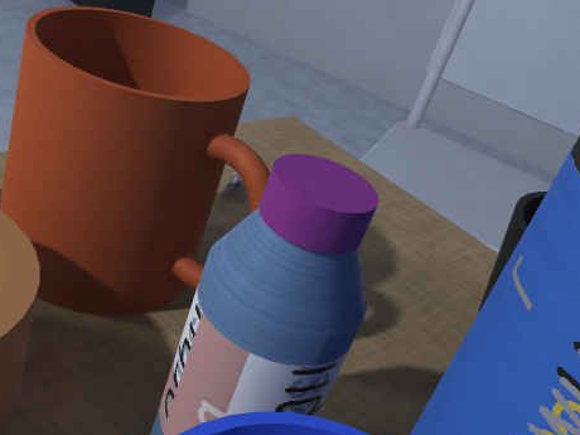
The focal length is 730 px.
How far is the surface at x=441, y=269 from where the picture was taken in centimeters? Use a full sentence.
The camera depth at the surface at x=441, y=269 is 40.7 cm.

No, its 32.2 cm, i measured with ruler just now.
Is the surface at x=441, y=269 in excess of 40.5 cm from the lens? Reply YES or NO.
NO.

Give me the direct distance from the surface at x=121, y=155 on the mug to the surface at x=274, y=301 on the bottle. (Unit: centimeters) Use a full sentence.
From the surface at x=121, y=155 on the mug to the surface at x=274, y=301 on the bottle it is 7.2 cm.

